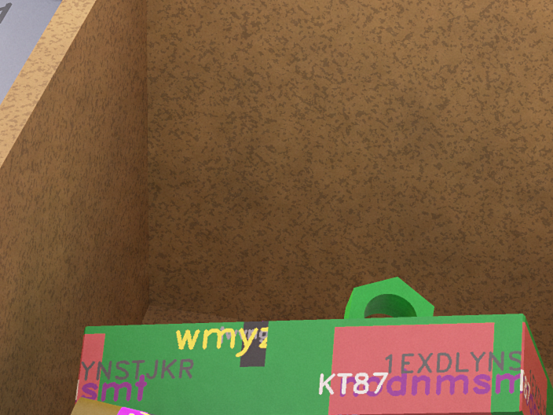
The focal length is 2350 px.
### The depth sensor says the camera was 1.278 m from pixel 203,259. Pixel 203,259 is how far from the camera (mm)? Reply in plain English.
Using the given value, 1278 mm.

